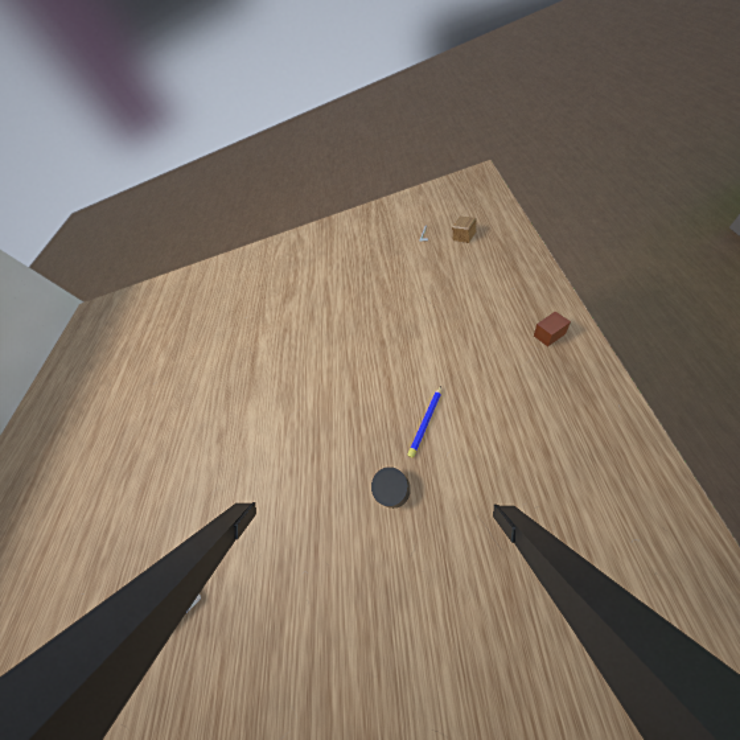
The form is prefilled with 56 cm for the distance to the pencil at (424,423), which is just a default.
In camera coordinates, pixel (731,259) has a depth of 123.3 cm.
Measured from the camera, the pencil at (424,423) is 36.7 cm away.
